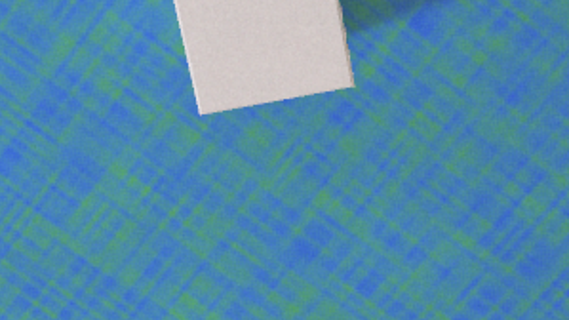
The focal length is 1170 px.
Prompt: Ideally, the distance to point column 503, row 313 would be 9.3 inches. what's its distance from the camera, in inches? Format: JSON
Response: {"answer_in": 20.1}

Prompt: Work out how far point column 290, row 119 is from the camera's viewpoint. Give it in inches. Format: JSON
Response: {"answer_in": 19}

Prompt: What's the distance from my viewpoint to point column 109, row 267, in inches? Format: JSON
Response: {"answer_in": 19.9}

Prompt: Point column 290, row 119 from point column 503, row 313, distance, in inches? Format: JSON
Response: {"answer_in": 5}

